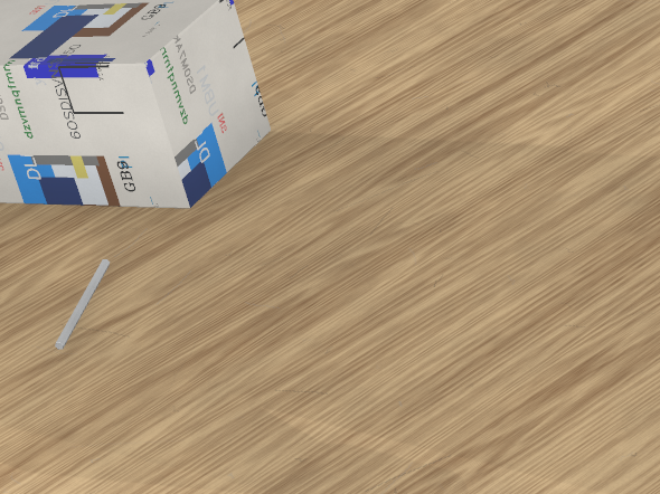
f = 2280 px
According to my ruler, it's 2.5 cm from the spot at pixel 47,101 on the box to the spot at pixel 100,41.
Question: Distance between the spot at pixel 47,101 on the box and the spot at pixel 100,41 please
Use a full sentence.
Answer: A string stretched from the spot at pixel 47,101 on the box to the spot at pixel 100,41 would measure 2.5 cm.

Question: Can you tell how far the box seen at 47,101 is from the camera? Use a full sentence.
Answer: The camera is separated from the box seen at 47,101 by 71.6 cm.

